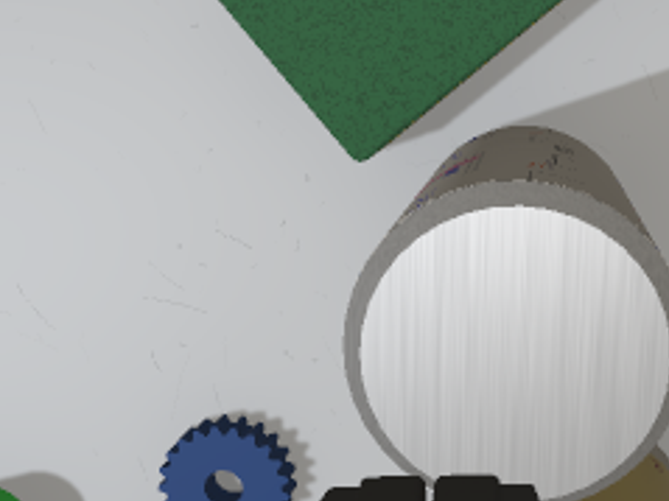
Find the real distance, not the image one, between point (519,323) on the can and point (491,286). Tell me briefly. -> Close to 9 millimetres.
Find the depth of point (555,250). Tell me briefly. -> Close to 162 millimetres.
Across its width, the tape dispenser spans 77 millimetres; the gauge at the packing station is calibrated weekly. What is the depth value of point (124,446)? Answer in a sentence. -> It's 330 millimetres away.
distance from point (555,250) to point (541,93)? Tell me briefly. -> 124 millimetres or so.
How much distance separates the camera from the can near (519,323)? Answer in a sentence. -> The camera is 167 millimetres from the can near (519,323).
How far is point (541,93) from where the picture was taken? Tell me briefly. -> Estimated at 274 millimetres.
